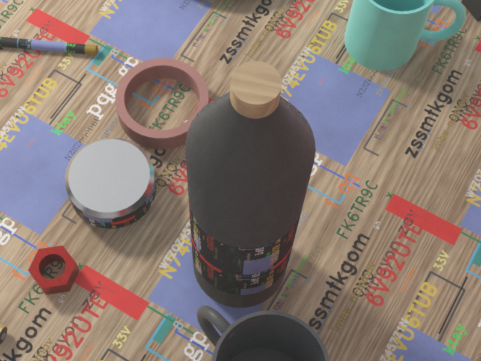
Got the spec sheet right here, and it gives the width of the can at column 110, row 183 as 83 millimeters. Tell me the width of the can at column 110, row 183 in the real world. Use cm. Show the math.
Physical size ≈ 8.3 cm, as given
There's nothing to calculate: the width is 8.3 cm.
